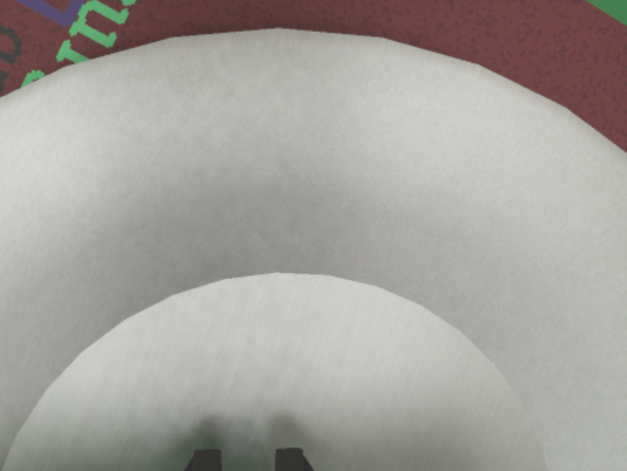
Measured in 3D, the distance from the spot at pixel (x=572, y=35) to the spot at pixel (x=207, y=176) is 9.7cm.
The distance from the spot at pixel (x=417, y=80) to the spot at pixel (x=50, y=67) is 8.2cm.
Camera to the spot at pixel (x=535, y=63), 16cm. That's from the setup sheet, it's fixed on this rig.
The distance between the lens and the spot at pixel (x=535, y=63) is 16cm.
